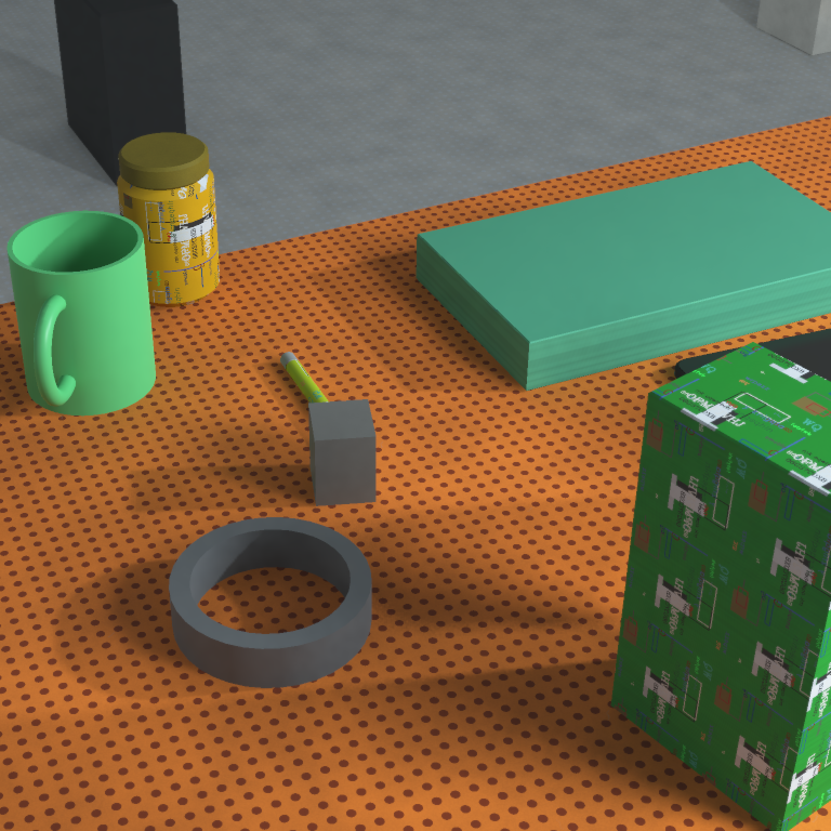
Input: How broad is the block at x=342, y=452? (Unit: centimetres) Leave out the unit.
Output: 3
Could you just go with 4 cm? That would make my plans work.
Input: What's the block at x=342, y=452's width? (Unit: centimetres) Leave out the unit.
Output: 3
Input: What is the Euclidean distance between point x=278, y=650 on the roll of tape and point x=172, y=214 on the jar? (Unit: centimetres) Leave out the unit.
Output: 35
